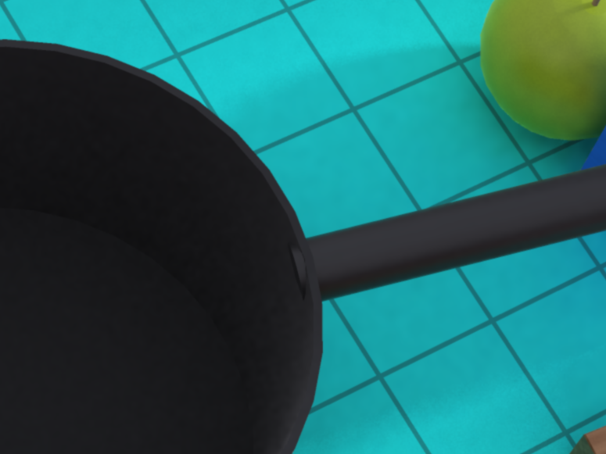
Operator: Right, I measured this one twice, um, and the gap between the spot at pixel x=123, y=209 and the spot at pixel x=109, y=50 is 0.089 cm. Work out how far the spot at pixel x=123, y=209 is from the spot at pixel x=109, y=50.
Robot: Roughly 0.089m. The 0.089 cm figure must have the wrong number or unit.
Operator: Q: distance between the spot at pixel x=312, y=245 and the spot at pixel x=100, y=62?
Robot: Approximately 0.097m.
